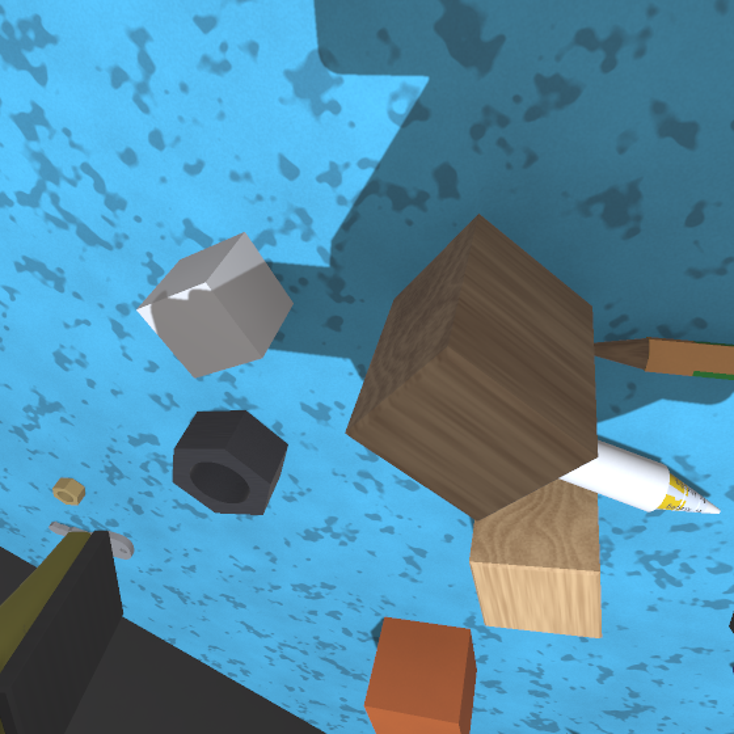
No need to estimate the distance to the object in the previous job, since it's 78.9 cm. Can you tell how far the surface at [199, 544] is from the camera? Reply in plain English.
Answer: About 31.9 cm from the camera.
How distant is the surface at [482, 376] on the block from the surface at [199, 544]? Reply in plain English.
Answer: Roughly 24 cm.
